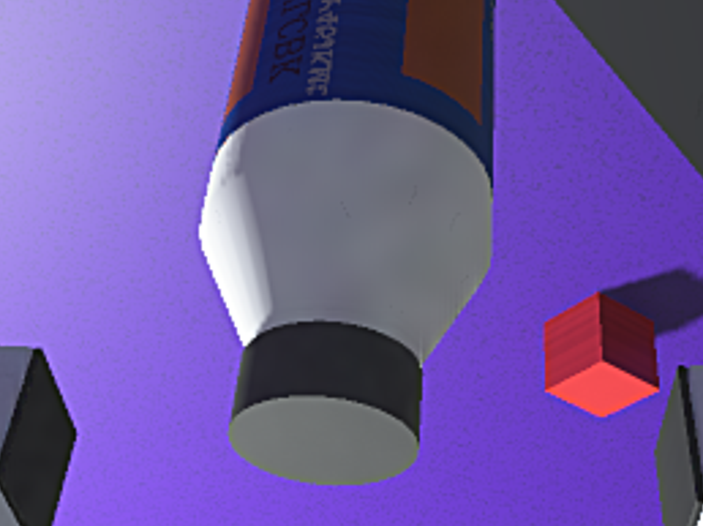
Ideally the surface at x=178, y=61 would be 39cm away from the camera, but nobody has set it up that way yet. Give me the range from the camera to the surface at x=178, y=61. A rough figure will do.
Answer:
approx. 29cm
